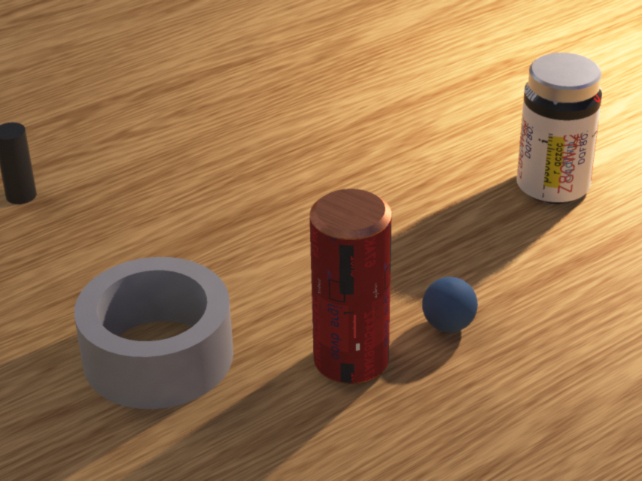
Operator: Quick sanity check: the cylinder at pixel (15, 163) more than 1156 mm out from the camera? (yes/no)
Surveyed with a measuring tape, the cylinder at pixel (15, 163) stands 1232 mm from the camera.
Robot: yes
